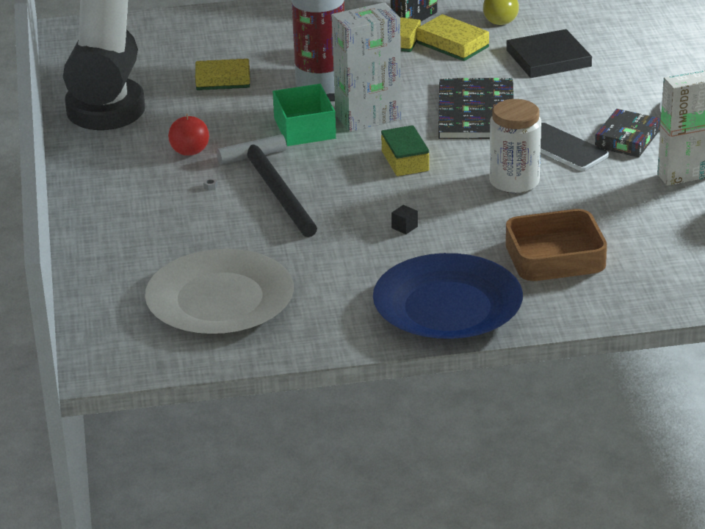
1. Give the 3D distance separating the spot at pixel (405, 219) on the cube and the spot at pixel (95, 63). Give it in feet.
2
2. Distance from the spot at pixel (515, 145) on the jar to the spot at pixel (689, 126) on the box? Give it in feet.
0.9
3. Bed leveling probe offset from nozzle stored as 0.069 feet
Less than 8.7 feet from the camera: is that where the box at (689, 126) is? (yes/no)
No
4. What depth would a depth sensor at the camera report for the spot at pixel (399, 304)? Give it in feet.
9.6
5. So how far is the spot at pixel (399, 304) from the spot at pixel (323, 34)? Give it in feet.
2.2
